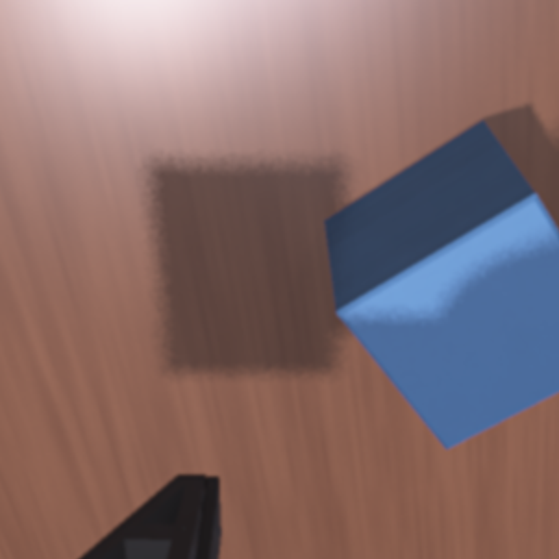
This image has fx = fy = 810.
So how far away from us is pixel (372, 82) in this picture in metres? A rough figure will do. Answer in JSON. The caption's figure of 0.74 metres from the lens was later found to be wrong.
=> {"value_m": 0.11}
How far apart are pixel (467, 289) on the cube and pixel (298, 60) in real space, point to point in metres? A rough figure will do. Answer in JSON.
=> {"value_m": 0.04}
